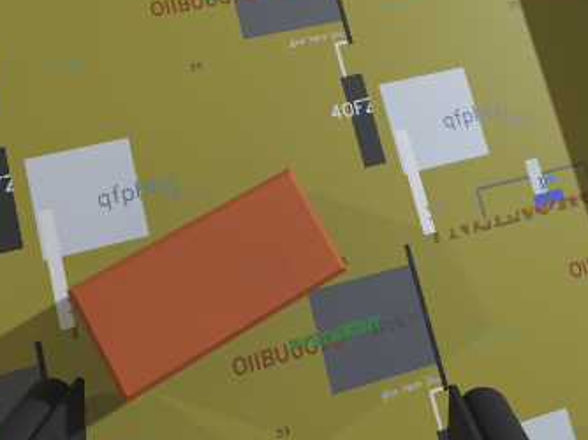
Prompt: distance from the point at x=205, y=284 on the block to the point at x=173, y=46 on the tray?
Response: 63 millimeters

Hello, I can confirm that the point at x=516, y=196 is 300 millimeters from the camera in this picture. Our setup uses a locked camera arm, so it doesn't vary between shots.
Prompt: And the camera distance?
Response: 300 millimeters

